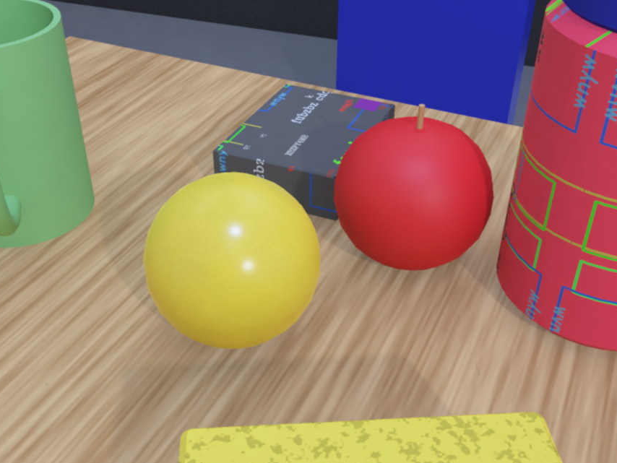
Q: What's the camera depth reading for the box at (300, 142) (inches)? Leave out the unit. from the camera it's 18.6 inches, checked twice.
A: 18.6
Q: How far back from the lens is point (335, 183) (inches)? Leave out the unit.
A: 15.9
